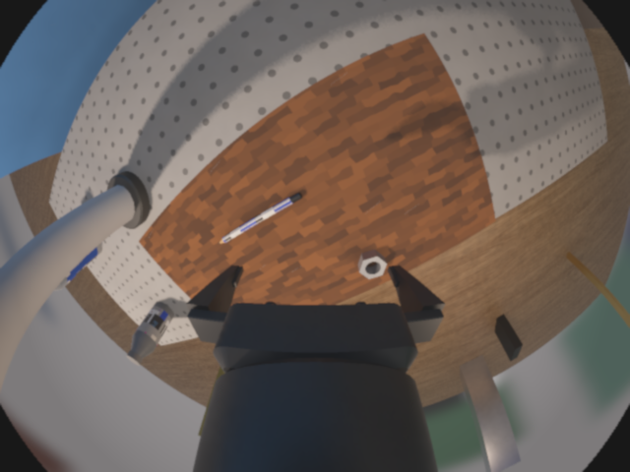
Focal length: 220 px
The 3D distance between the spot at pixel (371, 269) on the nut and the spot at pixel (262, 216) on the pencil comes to 157 millimeters.
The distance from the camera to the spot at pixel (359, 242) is 277 millimeters.
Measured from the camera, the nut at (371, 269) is 289 millimeters away.
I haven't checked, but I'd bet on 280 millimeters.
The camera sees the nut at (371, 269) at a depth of 289 millimeters.
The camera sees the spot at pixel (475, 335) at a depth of 1758 millimeters.
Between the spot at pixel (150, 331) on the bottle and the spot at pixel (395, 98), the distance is 518 millimeters.
